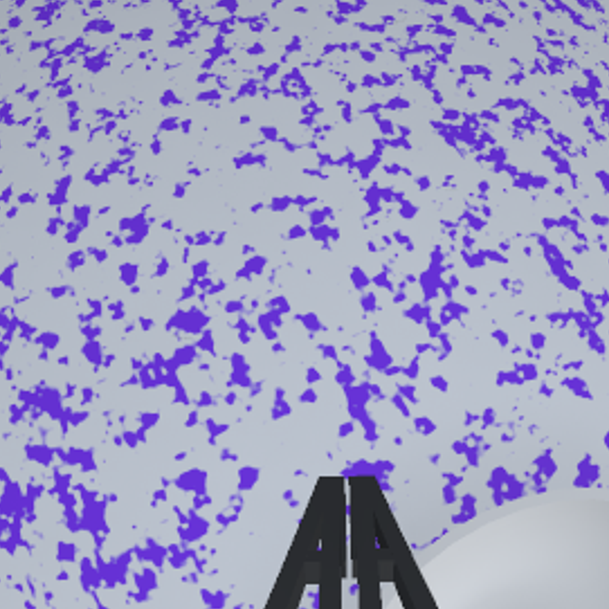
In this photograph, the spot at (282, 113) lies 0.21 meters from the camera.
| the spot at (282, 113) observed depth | 0.21 meters |
